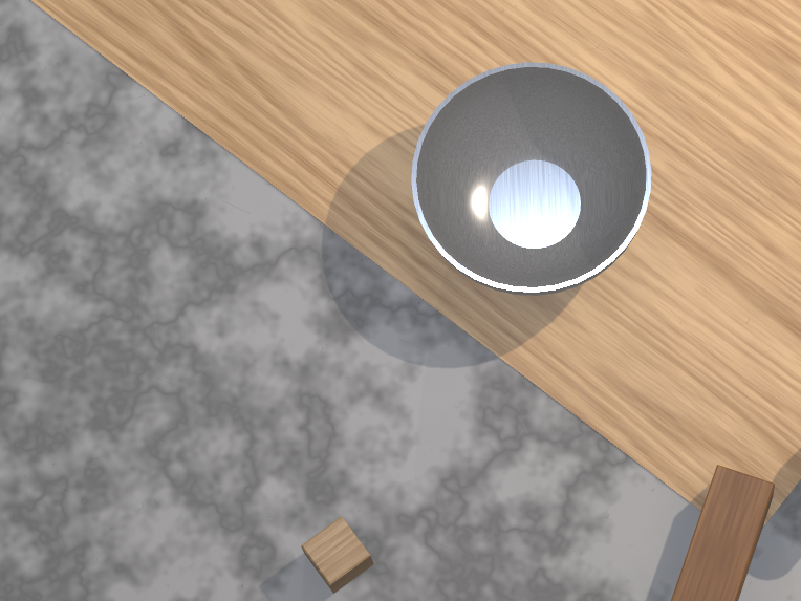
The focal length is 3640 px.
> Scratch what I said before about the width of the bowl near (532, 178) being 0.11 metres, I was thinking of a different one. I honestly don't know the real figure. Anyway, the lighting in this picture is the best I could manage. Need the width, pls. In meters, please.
0.14 metres.
